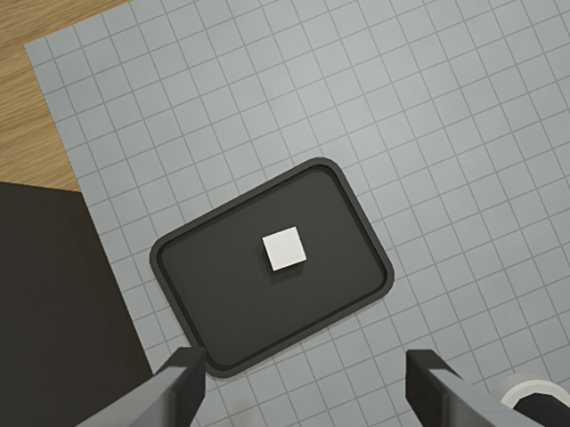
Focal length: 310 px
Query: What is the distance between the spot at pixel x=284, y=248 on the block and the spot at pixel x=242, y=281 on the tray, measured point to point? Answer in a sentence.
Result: As the crow flies, the spot at pixel x=284, y=248 on the block to the spot at pixel x=242, y=281 on the tray is 0.071 m.
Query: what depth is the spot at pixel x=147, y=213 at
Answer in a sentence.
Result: Measured from the camera, the spot at pixel x=147, y=213 is 0.363 m away.
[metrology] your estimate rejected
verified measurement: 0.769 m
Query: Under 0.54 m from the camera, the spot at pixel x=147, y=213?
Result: no
